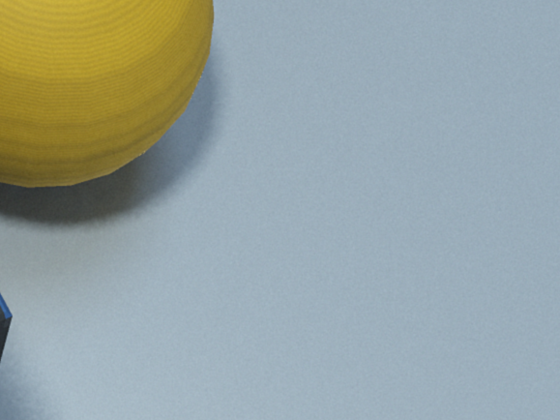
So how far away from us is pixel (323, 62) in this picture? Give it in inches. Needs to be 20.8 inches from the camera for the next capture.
16.7 inches
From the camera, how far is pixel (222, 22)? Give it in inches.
16.6 inches
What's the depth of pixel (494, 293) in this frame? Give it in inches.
16 inches
